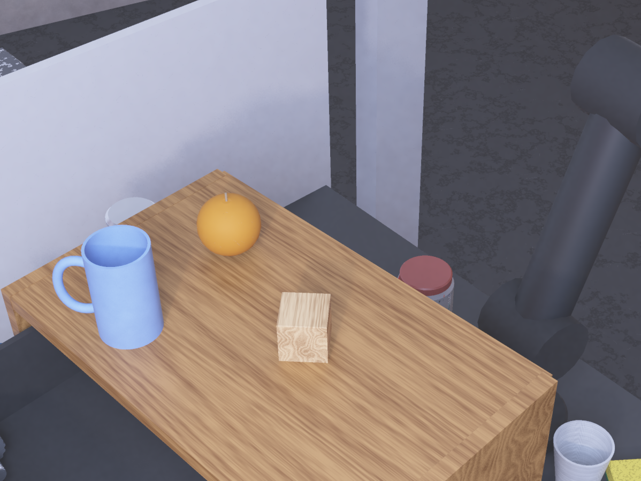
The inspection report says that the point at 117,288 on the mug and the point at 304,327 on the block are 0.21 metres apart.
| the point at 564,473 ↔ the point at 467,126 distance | 2.837 metres |
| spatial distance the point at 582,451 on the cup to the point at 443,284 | 0.351 metres |
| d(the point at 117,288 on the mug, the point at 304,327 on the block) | 0.21 metres |
